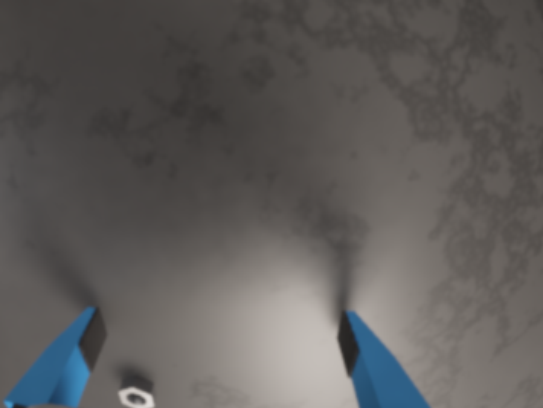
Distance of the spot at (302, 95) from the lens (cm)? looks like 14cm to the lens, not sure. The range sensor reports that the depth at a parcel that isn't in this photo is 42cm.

10.2cm

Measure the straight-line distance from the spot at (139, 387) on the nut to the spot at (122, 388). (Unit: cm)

0.9cm

